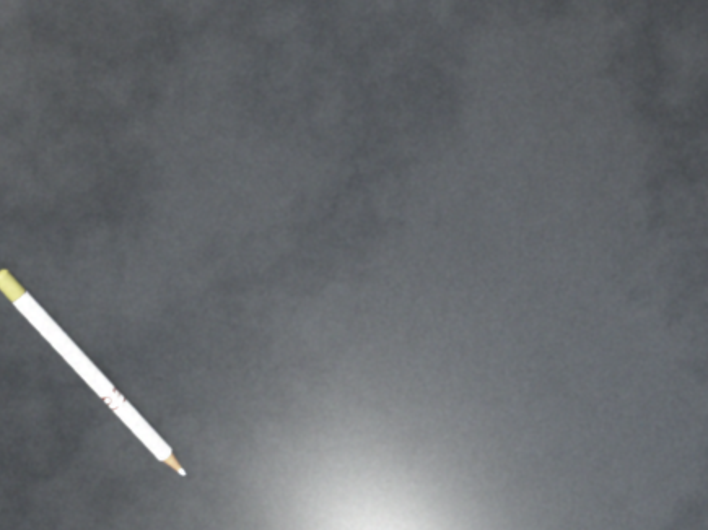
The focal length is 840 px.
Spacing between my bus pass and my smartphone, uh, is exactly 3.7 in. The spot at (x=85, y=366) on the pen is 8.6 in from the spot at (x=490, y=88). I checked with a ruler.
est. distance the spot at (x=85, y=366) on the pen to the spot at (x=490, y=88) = 8.6 in
